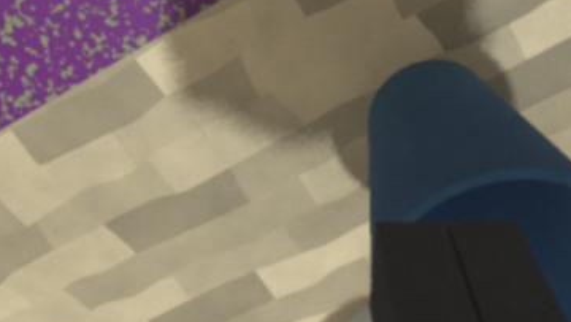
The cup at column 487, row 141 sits 16 cm from the camera.
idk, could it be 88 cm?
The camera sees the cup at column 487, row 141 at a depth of 16 cm.
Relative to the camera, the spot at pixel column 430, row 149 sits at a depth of 17 cm.
